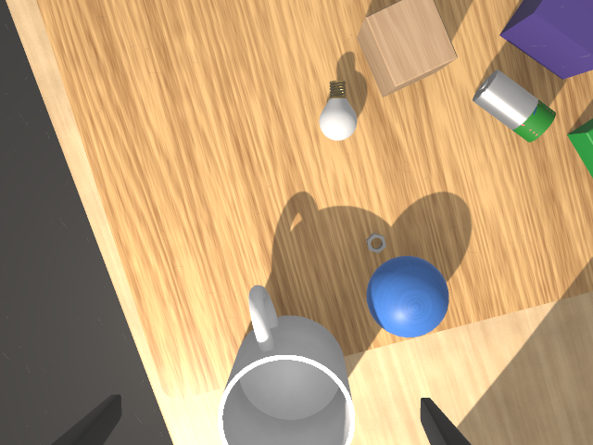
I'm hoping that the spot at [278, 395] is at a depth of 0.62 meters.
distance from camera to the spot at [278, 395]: 0.4 meters.
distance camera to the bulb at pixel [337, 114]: 0.35 meters.
